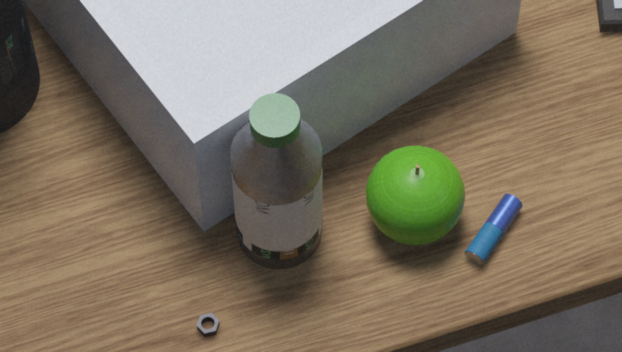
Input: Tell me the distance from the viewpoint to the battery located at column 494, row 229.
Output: 1.36 metres
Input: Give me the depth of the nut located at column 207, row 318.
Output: 1.34 metres
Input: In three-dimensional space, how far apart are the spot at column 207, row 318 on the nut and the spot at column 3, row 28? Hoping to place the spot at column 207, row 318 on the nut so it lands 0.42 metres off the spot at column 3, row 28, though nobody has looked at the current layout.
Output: 0.22 metres
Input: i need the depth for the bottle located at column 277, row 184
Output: 1.26 metres
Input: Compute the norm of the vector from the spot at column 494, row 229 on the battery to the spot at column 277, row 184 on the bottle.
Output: 0.17 metres
